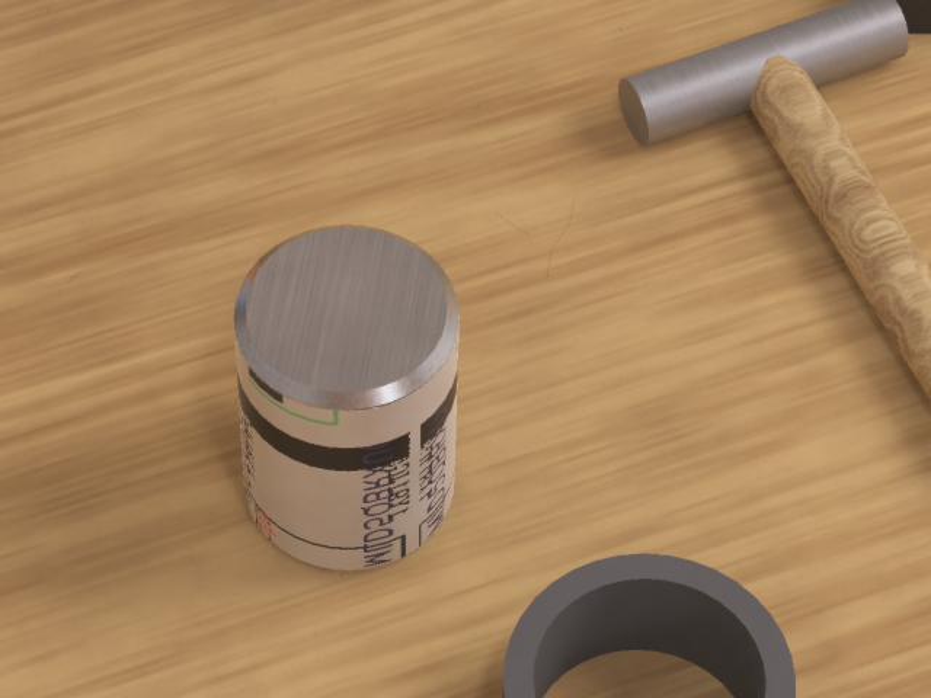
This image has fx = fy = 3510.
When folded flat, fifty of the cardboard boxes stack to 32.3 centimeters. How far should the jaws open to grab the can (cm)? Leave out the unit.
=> 7.3
